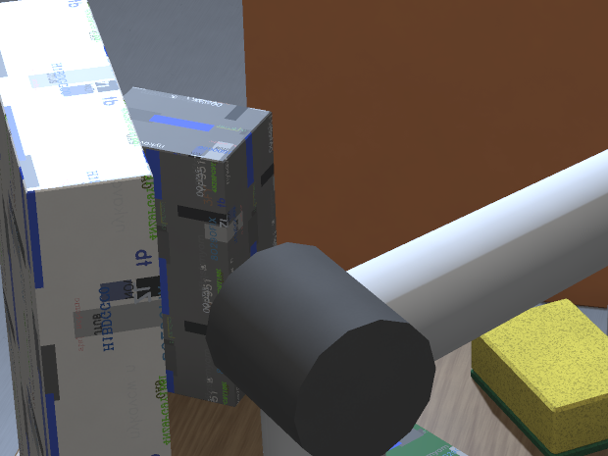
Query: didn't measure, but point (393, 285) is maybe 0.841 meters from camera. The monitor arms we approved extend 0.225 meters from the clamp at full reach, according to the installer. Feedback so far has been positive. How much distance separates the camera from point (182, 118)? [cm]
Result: 147.1
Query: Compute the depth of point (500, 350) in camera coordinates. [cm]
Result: 148.3
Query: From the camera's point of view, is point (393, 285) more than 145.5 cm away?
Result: no
